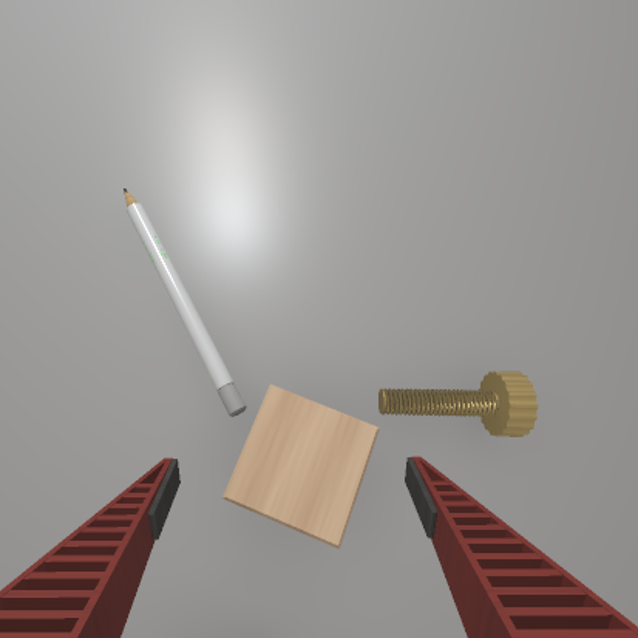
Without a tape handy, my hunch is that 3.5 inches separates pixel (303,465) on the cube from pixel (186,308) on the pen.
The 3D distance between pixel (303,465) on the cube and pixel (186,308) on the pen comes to 3.9 inches.
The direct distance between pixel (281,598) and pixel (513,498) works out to 4.4 inches.
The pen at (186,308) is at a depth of 7.7 inches.
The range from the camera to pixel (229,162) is 9.4 inches.
